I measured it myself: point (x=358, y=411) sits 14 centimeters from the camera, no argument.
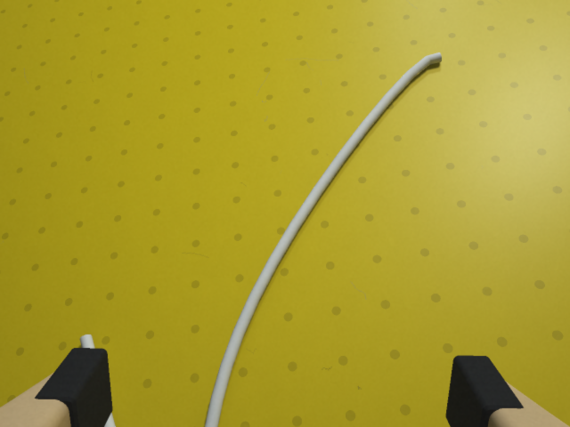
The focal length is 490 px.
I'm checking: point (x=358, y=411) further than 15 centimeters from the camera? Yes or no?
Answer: no
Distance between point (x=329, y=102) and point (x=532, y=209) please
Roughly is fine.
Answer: approx. 8 centimeters
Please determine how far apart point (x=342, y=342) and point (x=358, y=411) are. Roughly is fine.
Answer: approx. 2 centimeters
